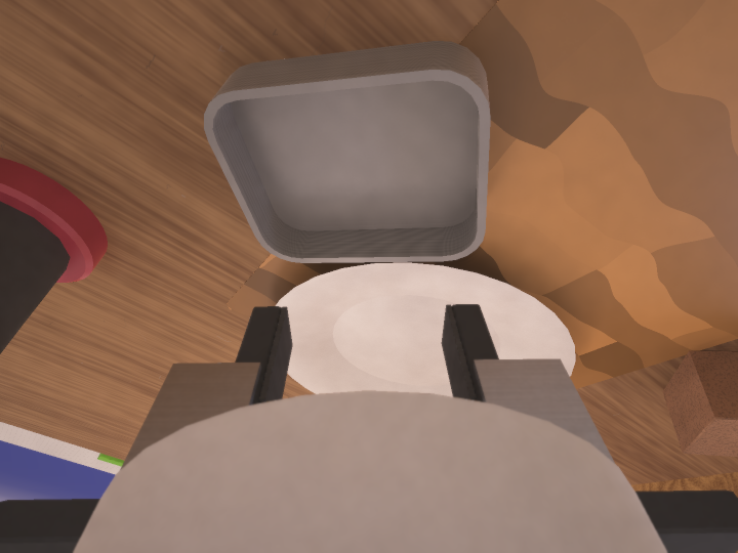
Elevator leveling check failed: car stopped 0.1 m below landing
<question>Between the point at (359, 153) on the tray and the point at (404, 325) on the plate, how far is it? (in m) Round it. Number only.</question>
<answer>0.14</answer>
